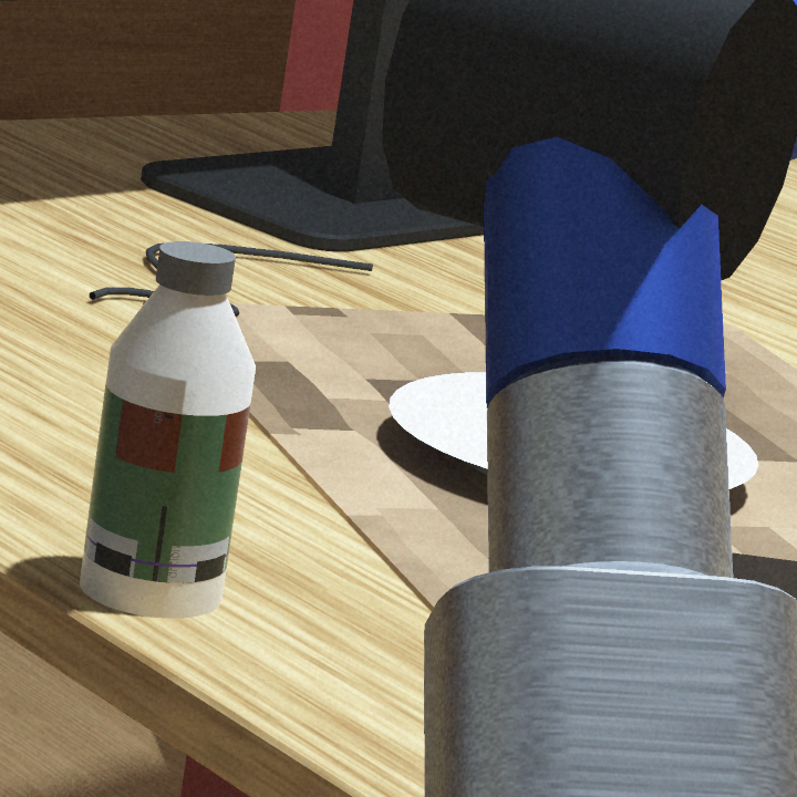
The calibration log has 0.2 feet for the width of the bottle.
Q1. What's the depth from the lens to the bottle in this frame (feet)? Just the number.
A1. 4.4

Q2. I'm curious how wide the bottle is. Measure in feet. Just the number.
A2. 0.2

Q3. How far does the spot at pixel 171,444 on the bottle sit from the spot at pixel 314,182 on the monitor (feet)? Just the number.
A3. 2.6

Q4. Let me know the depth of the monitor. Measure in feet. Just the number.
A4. 7

